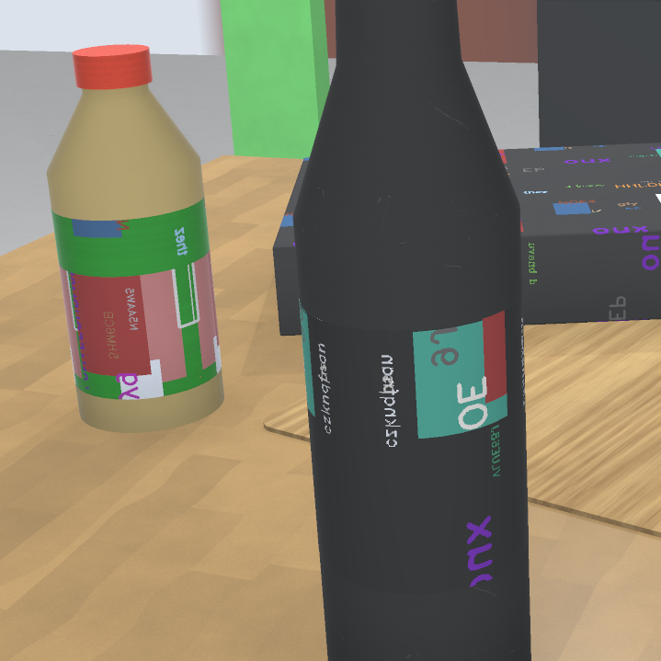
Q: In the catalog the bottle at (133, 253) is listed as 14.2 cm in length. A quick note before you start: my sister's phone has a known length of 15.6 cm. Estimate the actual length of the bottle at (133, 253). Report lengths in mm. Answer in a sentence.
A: It's 142 mm long.
